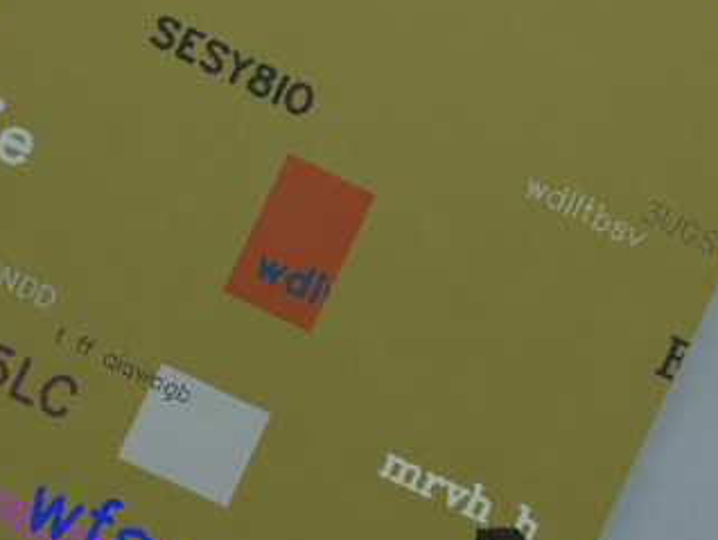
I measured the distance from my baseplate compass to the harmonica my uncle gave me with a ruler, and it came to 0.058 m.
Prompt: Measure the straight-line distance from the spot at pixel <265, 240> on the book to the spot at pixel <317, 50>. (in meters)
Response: ~0.04 m.

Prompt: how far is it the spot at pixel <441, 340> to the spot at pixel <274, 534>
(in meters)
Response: ~0.05 m.

